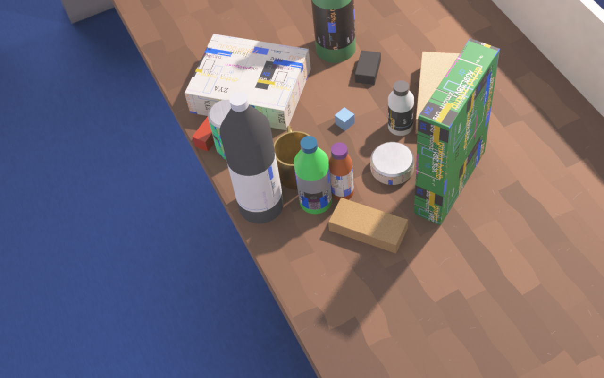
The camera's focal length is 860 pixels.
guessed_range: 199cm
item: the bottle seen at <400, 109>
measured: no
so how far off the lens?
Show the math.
Real size ≈ 5.0 cm
Opposite edges: (388, 107), (413, 107)
Size in pixels = 413 - 388 = 25 px
Depth = focal length * real size / size in pixels = 860 * 5.0 / 25 = 172.0 cm
